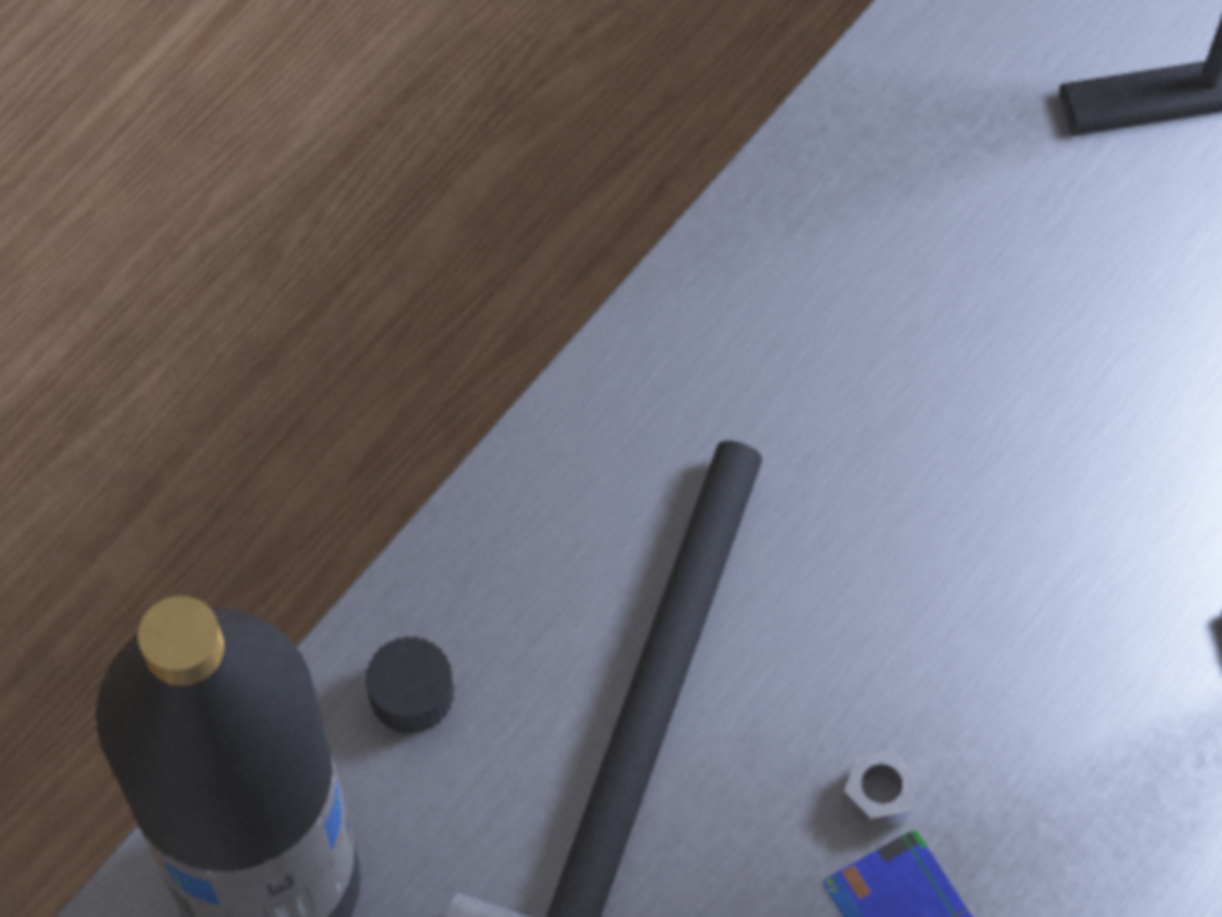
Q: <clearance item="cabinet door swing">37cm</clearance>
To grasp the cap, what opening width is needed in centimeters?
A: roughly 4.1cm
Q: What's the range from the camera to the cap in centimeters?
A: roughly 130.9cm
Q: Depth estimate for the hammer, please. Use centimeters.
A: roughly 129.2cm
